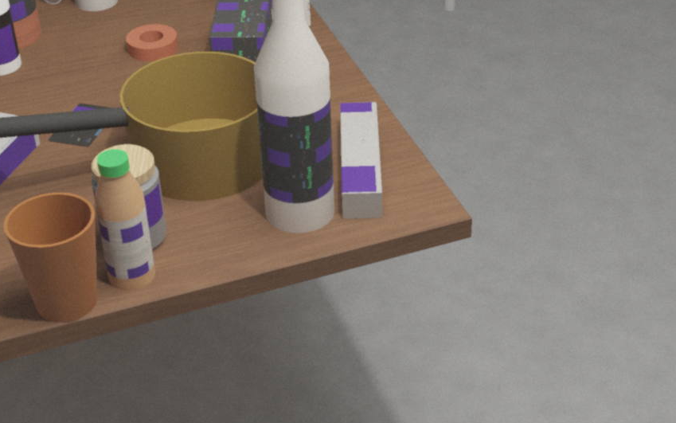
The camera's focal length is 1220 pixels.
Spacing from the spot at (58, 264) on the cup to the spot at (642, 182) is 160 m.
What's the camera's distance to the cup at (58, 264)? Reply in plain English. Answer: Close to 116.7 centimetres.
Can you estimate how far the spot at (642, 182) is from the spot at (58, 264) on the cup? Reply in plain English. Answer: It looks closer to 160 centimetres, so I'd double-check that 160 m.
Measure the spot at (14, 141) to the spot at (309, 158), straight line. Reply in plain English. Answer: approx 37.4 centimetres
